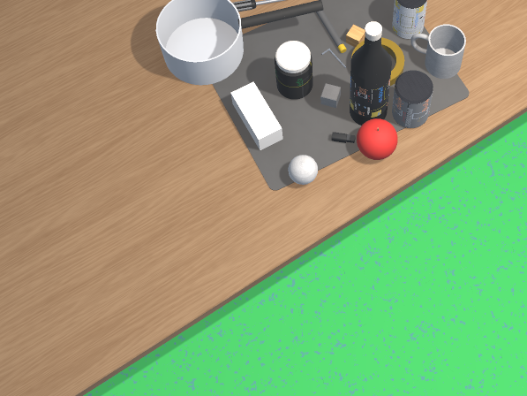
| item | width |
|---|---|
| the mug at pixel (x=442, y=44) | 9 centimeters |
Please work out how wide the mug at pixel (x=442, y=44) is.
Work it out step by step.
True span ≈ 9.0 cm (from the question)
So the width is 9.0 cm.
